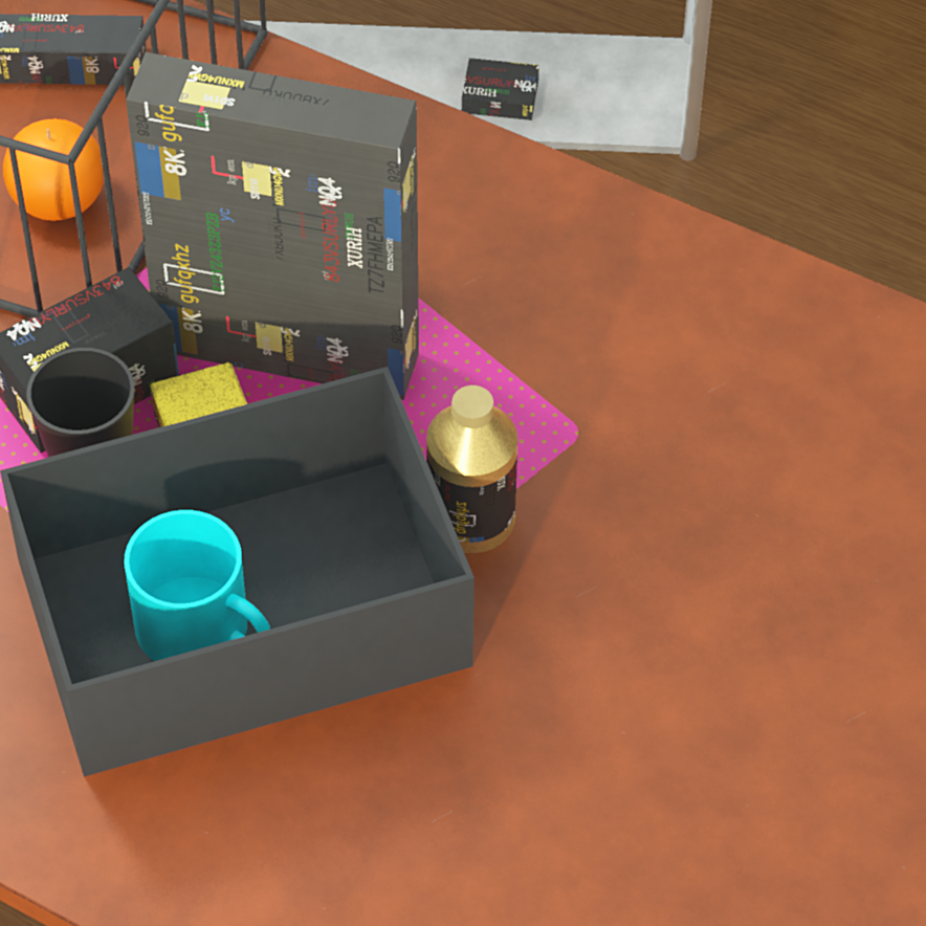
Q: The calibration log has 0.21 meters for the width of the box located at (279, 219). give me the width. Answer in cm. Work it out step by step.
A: Actual size = 21.0 cm (given)
There's nothing to calculate: the width is 21.0 cm.
